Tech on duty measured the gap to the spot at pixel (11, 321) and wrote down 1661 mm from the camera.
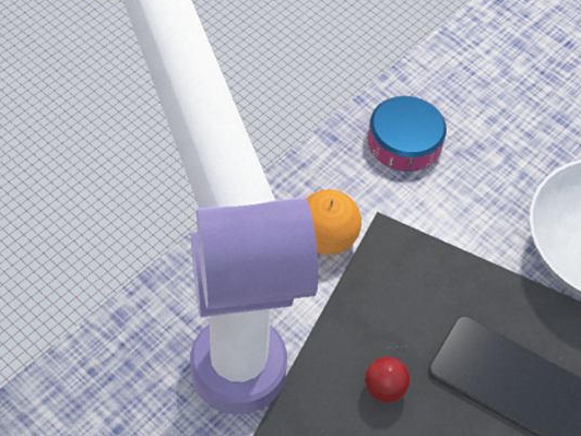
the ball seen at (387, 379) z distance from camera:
956 mm.
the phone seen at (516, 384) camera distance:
992 mm.
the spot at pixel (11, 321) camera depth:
1661 mm.
